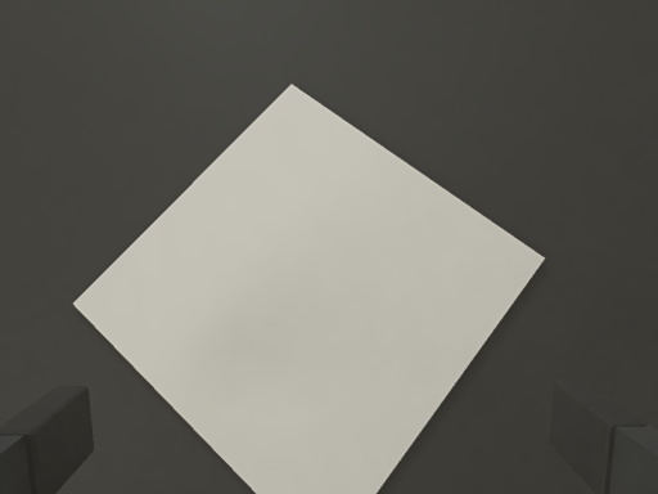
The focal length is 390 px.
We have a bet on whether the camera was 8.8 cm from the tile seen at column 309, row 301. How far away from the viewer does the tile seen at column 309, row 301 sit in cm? 12.1 cm
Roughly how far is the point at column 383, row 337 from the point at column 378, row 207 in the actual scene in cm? 4.2 cm
